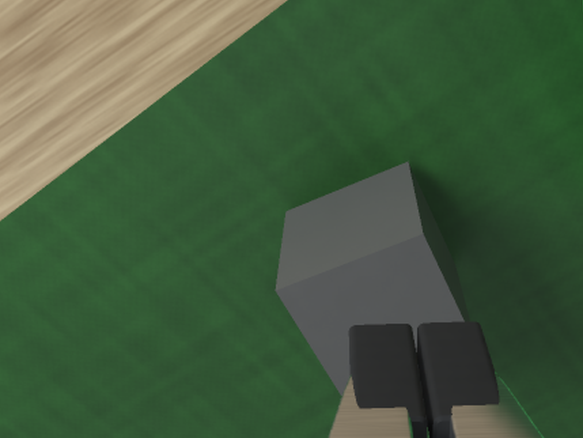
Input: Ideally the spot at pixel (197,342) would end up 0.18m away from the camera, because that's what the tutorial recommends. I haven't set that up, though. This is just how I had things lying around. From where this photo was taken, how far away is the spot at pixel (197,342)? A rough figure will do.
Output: 0.23m
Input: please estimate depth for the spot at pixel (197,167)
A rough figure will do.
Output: 0.2m
